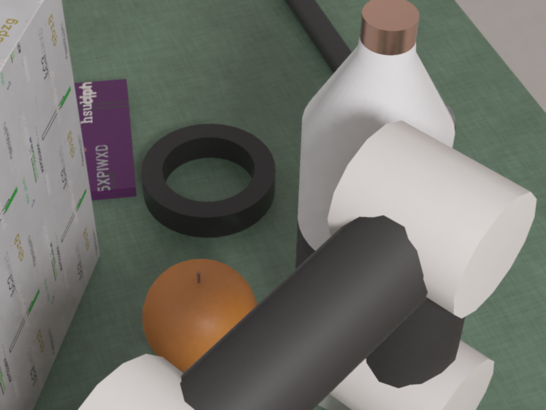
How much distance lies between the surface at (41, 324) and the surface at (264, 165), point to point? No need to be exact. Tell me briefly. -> Looks like 10 inches.
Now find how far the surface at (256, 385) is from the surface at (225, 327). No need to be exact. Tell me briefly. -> Somewhere around 11 inches.
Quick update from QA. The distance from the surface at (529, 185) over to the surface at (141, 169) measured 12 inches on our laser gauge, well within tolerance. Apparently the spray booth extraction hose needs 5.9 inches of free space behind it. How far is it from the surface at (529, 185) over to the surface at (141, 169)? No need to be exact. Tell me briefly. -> 12 inches
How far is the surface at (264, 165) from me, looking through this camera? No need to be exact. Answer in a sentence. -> That's 33 inches.
